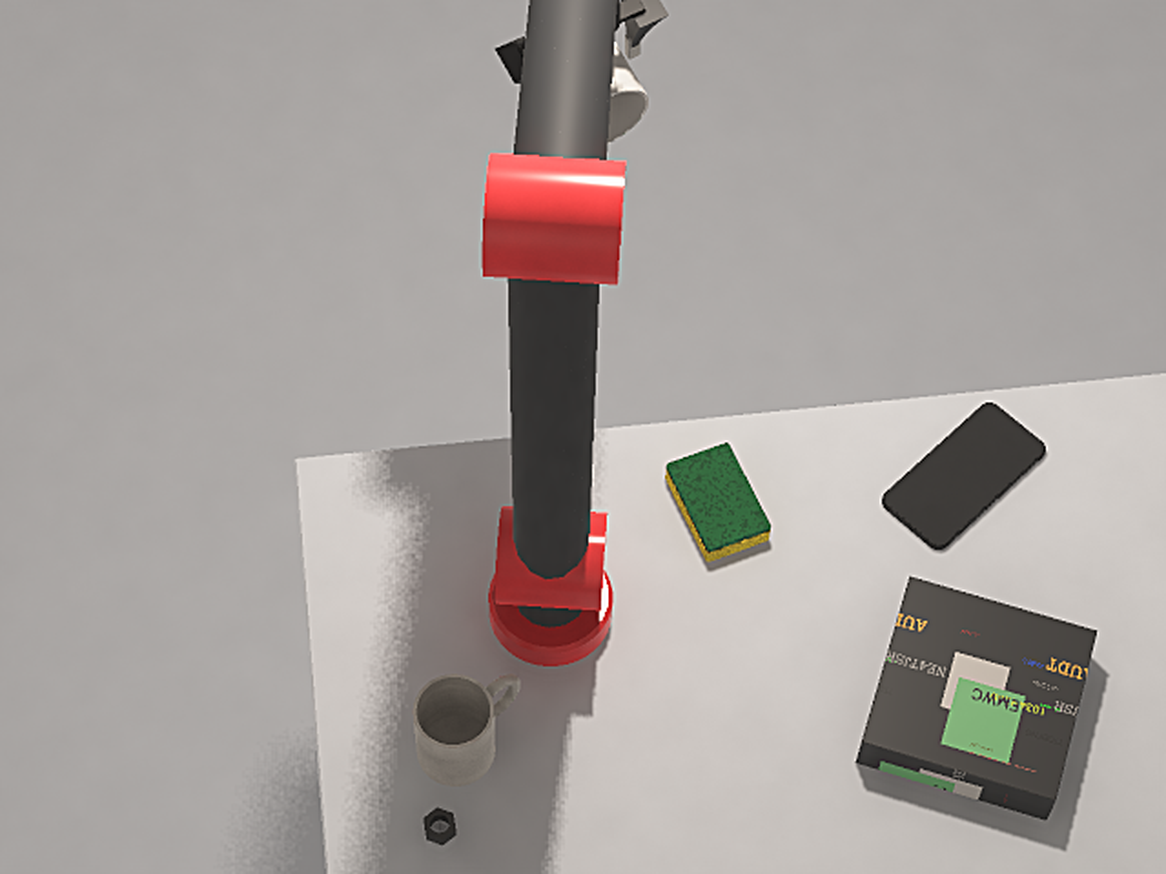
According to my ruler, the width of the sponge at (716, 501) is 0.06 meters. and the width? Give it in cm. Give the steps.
True span = 6.0 cm, as given
So the width is 6.0 cm.
